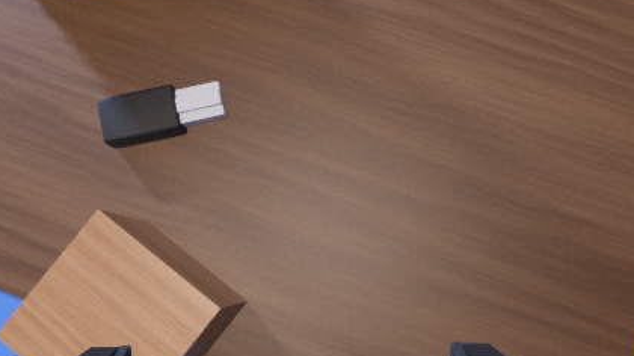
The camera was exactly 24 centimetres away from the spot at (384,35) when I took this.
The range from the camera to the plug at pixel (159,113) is 23 centimetres.
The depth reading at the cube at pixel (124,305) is 18 centimetres.
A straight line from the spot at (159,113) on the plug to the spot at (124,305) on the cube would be 7 centimetres long.
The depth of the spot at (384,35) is 24 centimetres.
